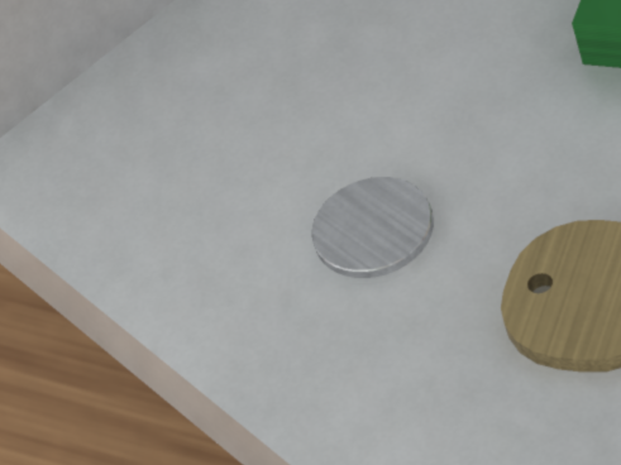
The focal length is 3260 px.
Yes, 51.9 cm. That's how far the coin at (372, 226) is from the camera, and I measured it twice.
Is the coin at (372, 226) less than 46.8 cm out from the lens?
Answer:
no
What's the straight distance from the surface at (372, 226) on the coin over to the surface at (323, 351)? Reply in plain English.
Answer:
2.4 cm
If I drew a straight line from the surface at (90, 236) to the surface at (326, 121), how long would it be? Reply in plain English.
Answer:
4.3 cm
